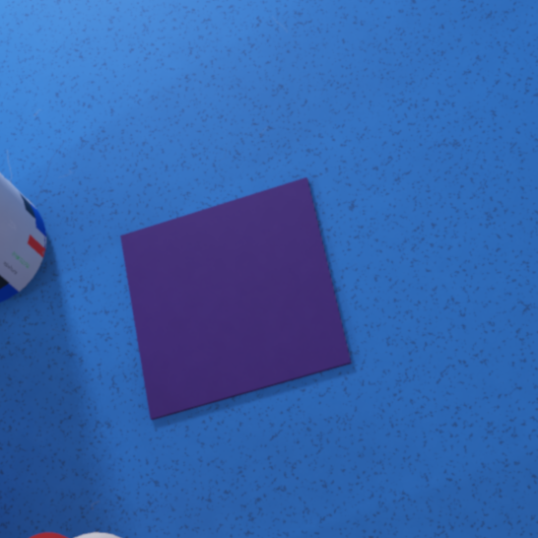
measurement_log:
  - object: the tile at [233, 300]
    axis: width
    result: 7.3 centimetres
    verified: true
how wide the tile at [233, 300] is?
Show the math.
True size ≈ 7.3 cm (your figure)
There's nothing to calculate: the width is 7.3 cm.
